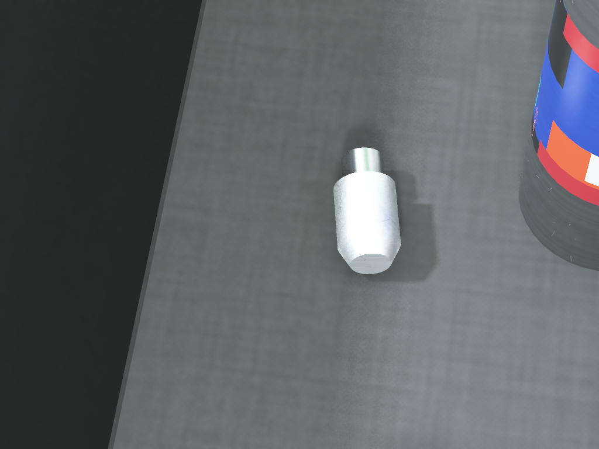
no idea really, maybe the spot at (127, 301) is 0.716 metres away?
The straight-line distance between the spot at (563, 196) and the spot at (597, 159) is 0.03 metres.
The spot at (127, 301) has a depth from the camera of 0.944 metres.
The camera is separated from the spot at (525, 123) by 0.639 metres.
